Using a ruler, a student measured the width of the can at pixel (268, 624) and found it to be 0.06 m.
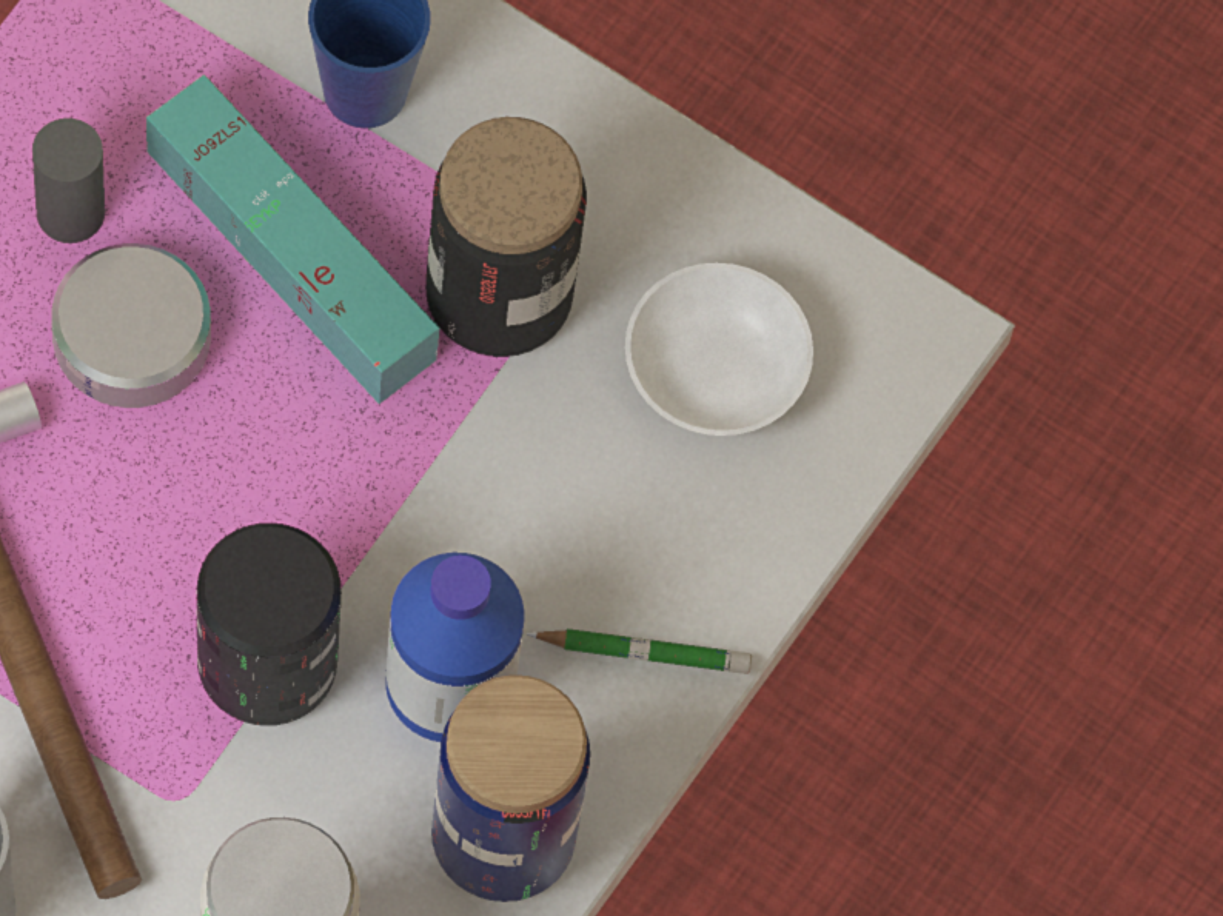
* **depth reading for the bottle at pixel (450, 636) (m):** 2.47
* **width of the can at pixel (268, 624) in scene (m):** 0.06
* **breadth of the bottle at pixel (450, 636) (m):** 0.06
